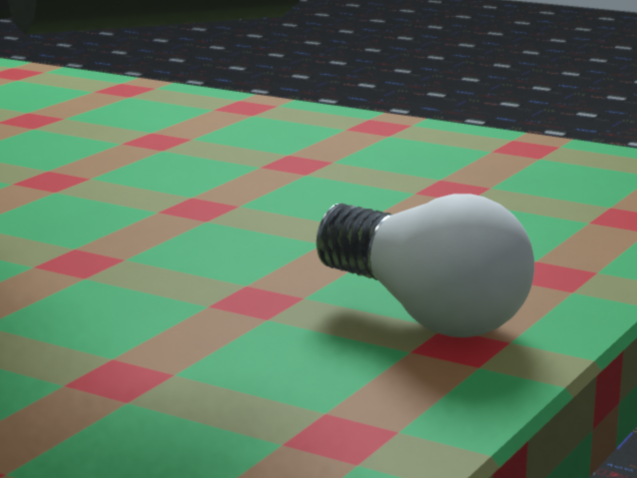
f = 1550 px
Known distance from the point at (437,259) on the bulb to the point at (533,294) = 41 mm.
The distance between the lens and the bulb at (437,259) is 267 mm.
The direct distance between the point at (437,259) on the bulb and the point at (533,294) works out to 41 mm.
